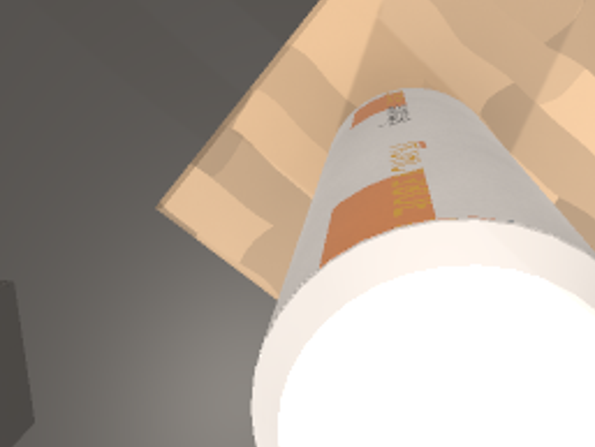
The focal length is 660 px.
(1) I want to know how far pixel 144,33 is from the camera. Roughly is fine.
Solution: 82 centimetres.
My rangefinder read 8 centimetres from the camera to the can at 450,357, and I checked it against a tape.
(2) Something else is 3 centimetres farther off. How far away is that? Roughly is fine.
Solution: 11 centimetres.
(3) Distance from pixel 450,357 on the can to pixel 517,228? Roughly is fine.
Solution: 2 centimetres.
